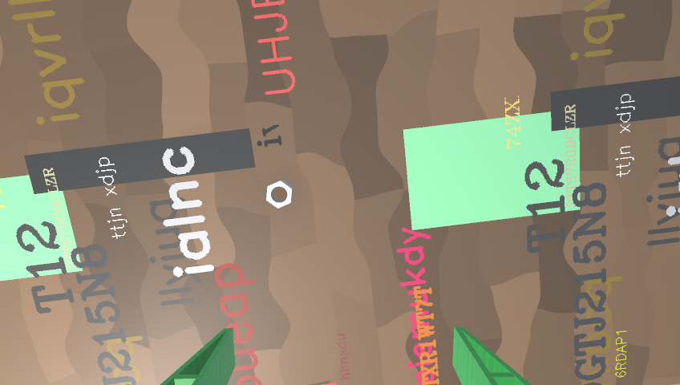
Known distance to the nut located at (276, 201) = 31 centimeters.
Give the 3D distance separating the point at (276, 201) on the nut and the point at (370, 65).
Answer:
Straight line: 14.5 centimeters.
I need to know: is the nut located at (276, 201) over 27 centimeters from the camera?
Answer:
Yes.
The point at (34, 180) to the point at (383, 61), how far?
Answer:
I get 32.9 centimeters.
